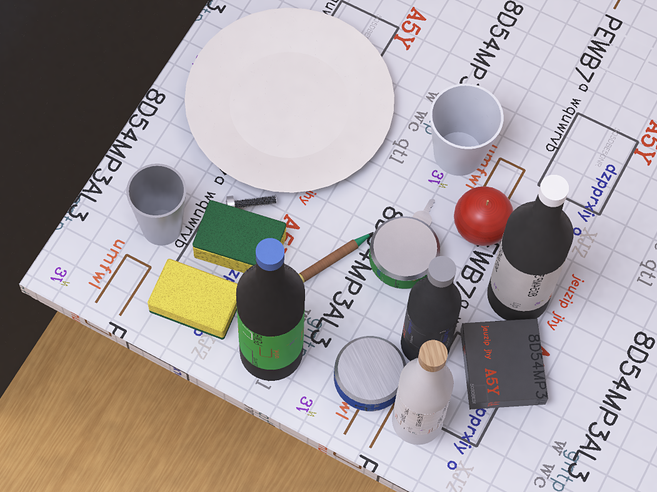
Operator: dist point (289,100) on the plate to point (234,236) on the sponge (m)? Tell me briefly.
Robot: Going straight from point (289,100) on the plate to point (234,236) on the sponge covers 0.22 meters.
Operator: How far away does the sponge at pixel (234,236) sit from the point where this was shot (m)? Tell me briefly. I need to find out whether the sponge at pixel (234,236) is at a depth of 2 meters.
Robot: The sponge at pixel (234,236) is at a depth of 2.07 meters.
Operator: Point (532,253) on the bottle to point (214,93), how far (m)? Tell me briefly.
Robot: The distance from point (532,253) on the bottle to point (214,93) is 0.51 meters.
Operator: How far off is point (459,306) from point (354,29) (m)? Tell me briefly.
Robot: The straight-line distance between point (354,29) and point (459,306) is 0.46 meters.
